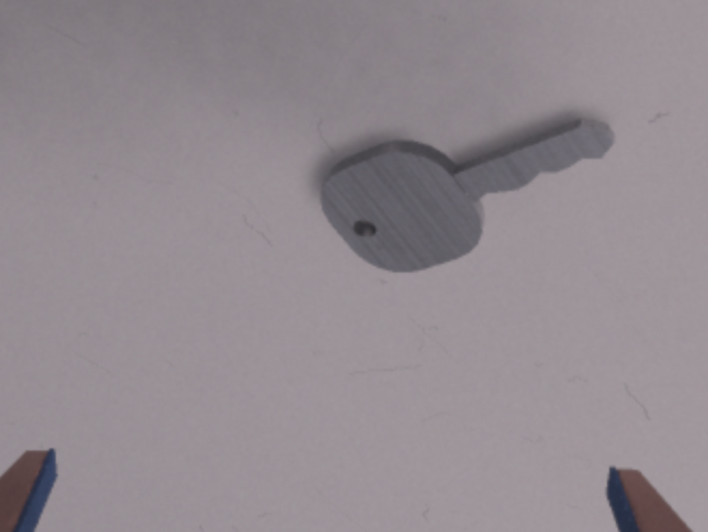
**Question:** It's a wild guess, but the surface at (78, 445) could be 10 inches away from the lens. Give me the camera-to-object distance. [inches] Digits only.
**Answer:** 9.7

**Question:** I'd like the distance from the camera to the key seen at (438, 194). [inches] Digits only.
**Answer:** 6.3

